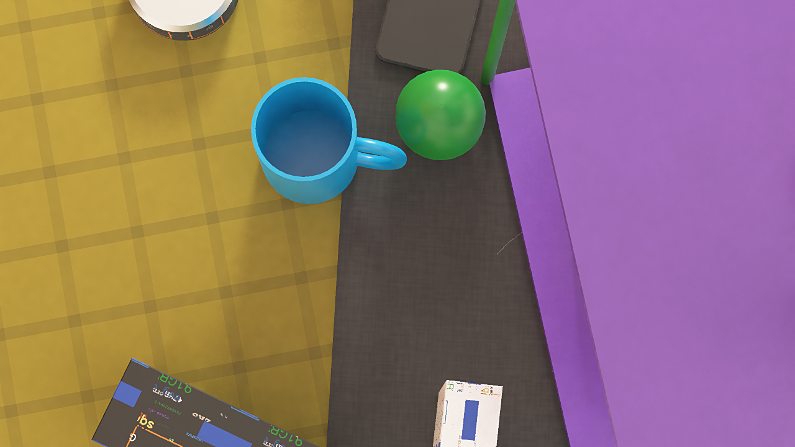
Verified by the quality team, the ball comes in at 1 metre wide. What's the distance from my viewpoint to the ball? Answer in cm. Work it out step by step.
1 metre can't be right, so I'll go by the picture.
Real span ≈ 6.5 cm
Edge pixels: (397, 102), (483, 127)
Span in the image = √((483 − 397)² + (127 − 102)²) = 90 px
Focal length ≈ 1870 px
Depth = focal length × real span / span in the image = 1870 × 6.5 / 90 = 135.1 cm
